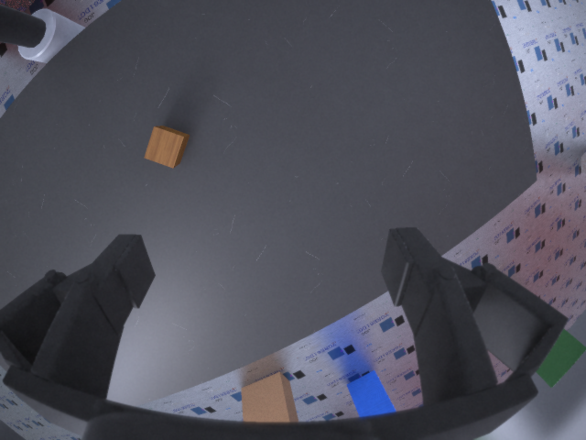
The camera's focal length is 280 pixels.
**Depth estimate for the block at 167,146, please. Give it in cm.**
34.5 centimetres

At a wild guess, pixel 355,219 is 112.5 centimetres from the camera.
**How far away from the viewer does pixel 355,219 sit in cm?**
47.9 centimetres

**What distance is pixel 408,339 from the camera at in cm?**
177.8 centimetres

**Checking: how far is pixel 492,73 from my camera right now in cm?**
42.6 centimetres

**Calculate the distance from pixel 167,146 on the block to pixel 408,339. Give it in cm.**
197.7 centimetres

